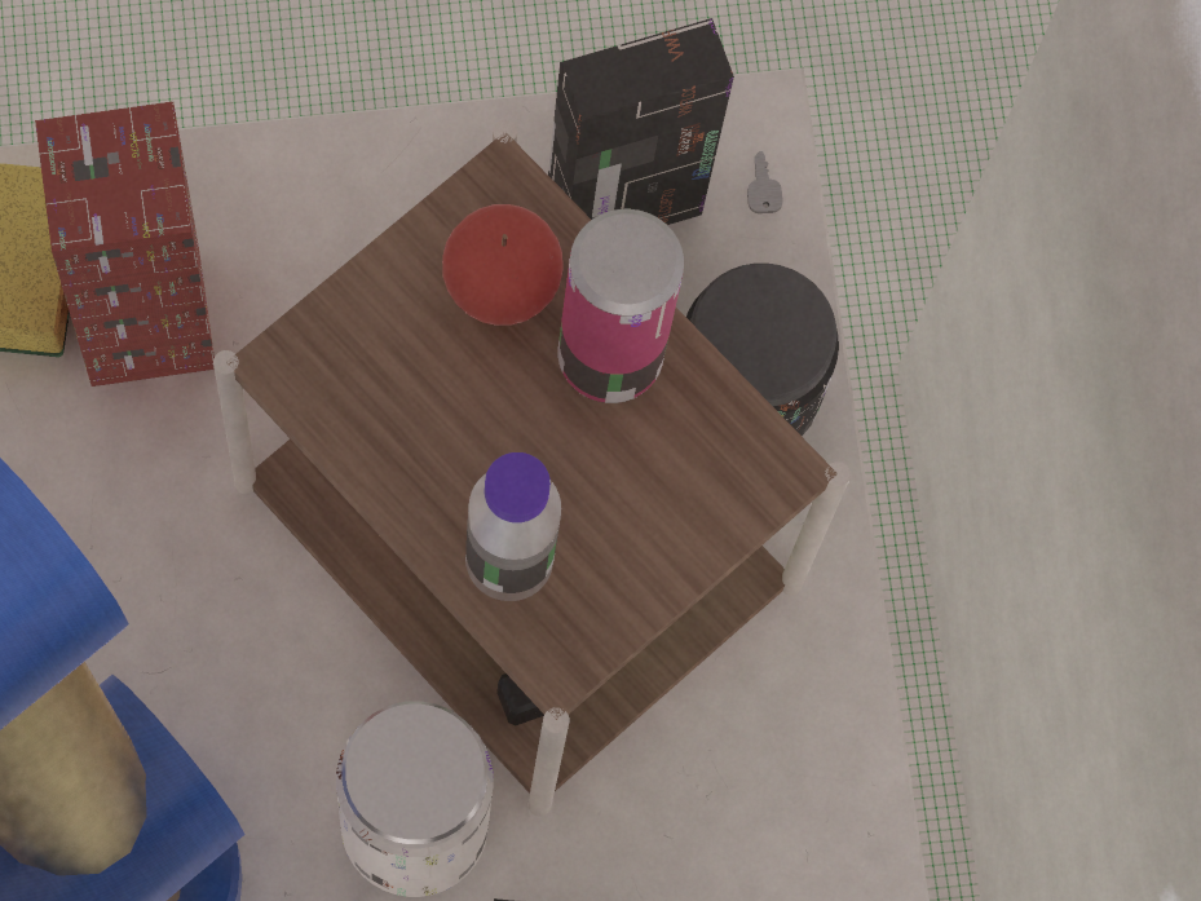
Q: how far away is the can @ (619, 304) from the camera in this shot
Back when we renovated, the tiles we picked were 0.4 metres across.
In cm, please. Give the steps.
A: Physical size ≈ 5.2 cm
Edge pixels: (565, 295), (672, 316)
Size in the image = sqrt((672 - 565)^2 + (316 - 295)^2) = 109 px
Focal length ≈ 3170 px
Depth = focal length * physical size / size in the image = 3170 * 5.2 / 109 = 151.2 cm
